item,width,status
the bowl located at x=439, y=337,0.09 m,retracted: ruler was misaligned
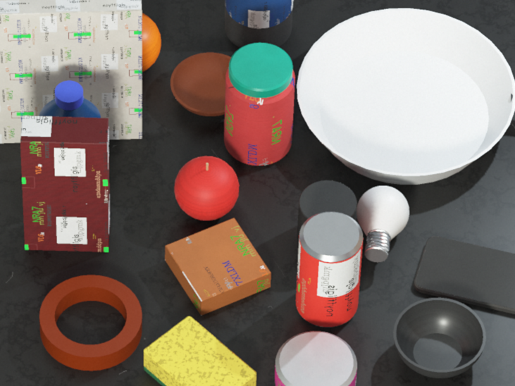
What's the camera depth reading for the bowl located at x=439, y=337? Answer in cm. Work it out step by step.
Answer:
Real size ≈ 9.6 cm
Opposite edges: (394, 338), (485, 338)
Size in pixels = 485 − 394 = 91 px
Focal length ≈ 3670 px
Distance from the camera = focal length × real size / size in pixels = 3670 × 9.6 / 91 = 387.2 cm
